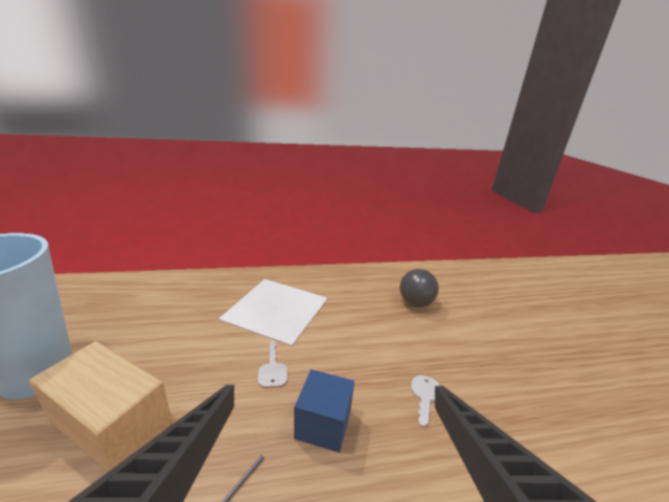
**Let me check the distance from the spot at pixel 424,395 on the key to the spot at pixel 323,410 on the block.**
101 millimetres

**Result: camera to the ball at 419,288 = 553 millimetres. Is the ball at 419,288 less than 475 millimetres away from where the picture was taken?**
No

